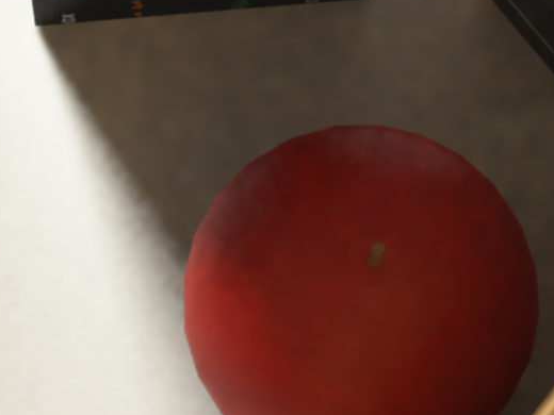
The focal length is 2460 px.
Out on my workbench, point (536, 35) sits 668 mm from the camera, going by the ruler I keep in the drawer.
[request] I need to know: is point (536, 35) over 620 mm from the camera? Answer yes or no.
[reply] Yes
